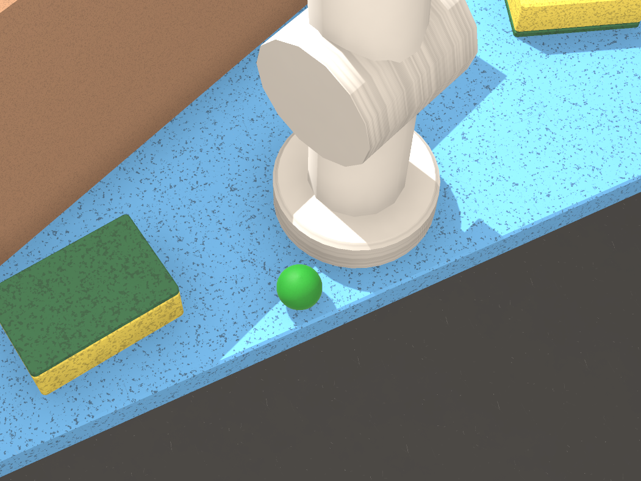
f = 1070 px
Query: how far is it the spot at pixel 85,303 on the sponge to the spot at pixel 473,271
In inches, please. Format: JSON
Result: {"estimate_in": 46.9}
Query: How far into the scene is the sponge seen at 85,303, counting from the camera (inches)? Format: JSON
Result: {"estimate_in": 28.6}
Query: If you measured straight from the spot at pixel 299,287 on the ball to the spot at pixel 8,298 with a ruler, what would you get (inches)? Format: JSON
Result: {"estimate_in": 7.9}
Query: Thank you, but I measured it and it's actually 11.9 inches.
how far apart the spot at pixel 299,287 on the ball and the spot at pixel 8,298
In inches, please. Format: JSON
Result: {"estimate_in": 11.9}
